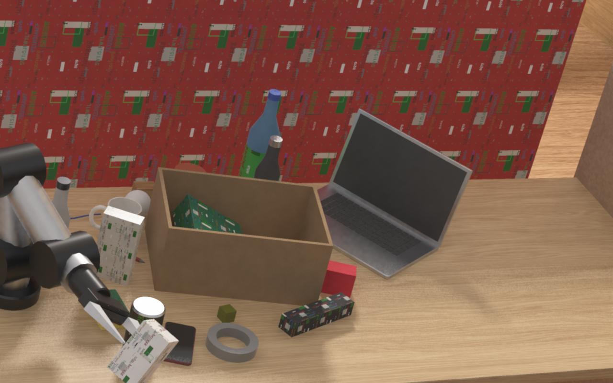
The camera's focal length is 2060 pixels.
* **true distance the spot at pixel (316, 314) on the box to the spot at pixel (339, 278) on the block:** 0.5 ft
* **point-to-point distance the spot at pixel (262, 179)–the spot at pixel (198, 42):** 1.6 ft
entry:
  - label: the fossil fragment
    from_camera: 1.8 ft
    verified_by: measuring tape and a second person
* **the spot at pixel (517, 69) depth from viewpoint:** 18.4 ft
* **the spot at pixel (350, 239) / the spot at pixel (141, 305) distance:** 2.6 ft
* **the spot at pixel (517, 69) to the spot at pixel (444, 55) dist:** 0.8 ft
